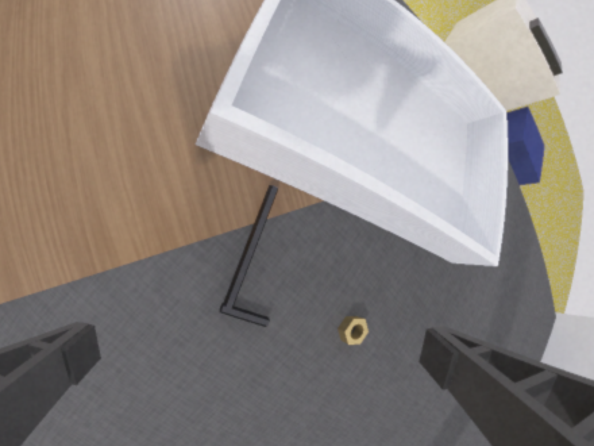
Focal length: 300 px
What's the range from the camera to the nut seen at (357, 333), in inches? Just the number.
8.6

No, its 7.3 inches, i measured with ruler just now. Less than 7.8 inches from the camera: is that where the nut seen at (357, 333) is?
Yes.

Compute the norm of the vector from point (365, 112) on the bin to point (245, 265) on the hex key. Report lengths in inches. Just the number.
5

